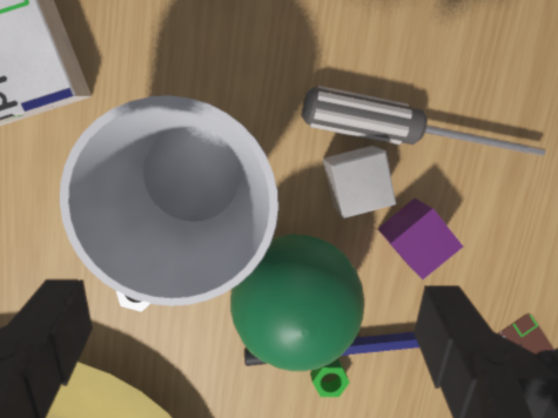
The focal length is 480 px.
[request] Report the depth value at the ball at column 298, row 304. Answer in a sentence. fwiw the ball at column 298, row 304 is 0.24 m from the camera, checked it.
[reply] You said it's 0.24 m.
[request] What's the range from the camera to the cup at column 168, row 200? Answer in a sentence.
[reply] It's 0.294 m away.
